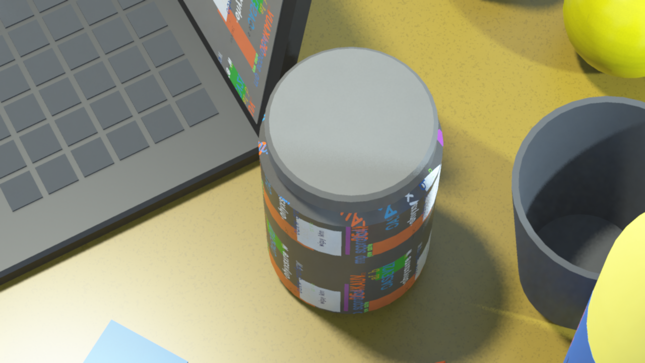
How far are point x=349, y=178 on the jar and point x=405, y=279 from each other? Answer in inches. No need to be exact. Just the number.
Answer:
4
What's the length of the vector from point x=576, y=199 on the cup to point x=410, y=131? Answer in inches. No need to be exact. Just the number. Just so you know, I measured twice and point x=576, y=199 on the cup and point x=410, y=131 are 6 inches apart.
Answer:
6
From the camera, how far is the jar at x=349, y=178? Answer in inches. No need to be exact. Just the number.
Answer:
27
